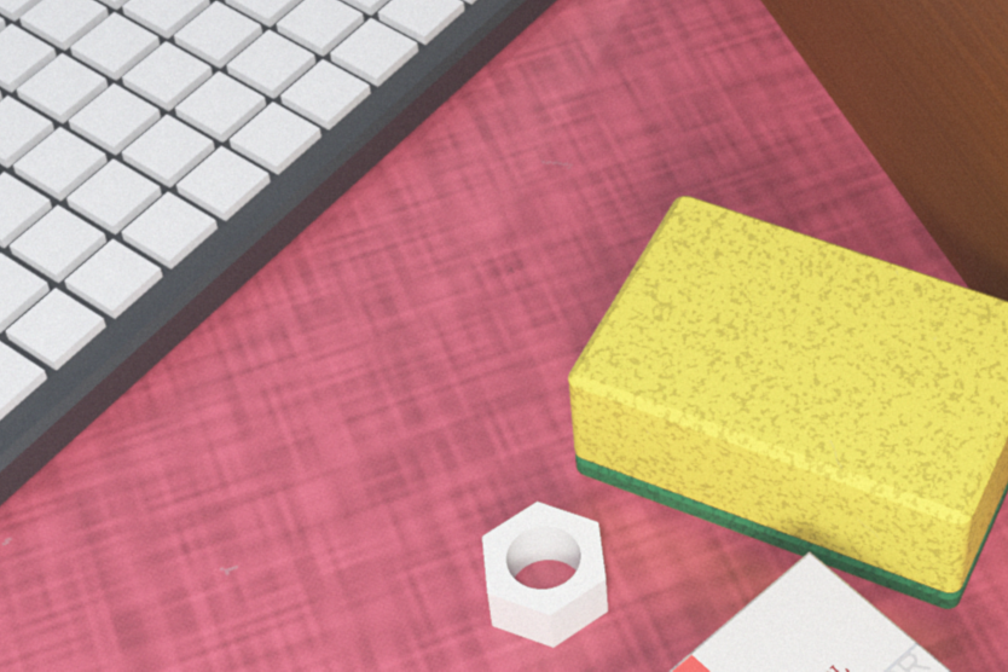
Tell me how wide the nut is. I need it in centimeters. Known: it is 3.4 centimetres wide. 3.4 centimetres wide.
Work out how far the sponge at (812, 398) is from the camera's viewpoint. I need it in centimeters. It's 68.8 centimetres away.
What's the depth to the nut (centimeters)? Depth: 70.3 centimetres.
